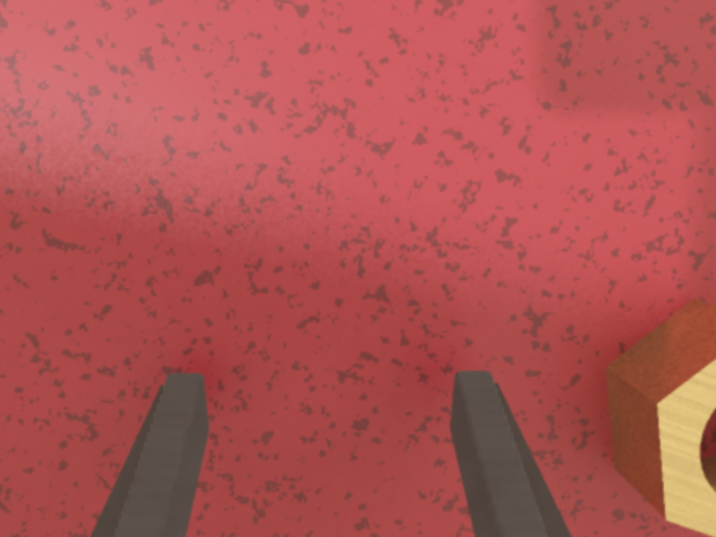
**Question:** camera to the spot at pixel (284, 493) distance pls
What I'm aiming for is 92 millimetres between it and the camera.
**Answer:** 119 millimetres.

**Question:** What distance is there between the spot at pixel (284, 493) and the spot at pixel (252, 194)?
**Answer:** 50 millimetres.

